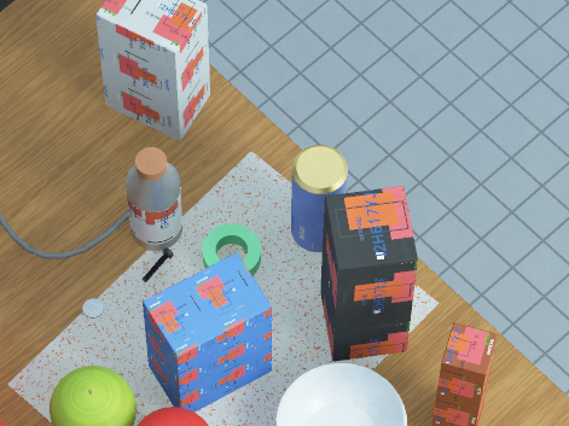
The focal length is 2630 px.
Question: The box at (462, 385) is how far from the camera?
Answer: 7.8 ft.

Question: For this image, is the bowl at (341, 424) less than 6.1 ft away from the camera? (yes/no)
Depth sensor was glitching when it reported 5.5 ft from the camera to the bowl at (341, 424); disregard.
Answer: No.

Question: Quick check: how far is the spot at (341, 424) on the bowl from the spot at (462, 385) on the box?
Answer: 0.6 ft.

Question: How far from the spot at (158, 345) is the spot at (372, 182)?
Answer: 3.5 ft.

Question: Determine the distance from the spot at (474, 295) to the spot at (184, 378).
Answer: 3.3 ft.

